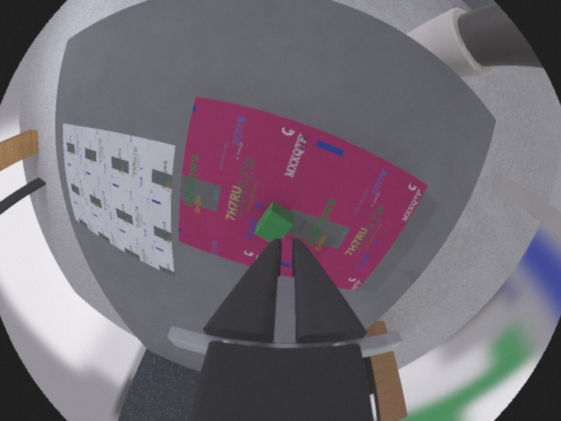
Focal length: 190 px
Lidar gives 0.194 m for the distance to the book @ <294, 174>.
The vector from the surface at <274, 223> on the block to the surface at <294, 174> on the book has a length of 0.055 m.
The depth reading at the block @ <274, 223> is 0.193 m.
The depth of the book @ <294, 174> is 0.194 m.
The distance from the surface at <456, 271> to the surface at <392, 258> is 2.298 m.
